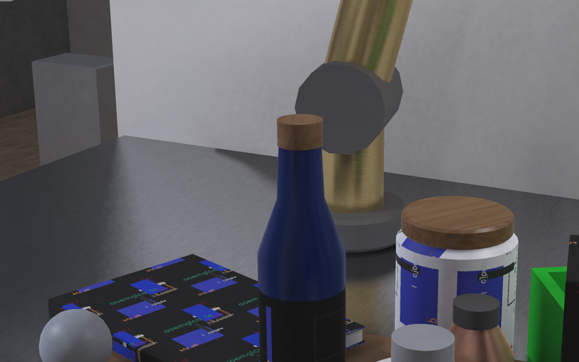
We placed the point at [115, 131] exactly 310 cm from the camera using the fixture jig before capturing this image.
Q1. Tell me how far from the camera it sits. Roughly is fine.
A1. 310 cm.

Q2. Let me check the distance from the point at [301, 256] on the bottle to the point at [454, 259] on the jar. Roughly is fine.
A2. 15 cm.

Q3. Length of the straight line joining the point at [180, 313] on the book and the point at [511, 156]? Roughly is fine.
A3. 65 cm.

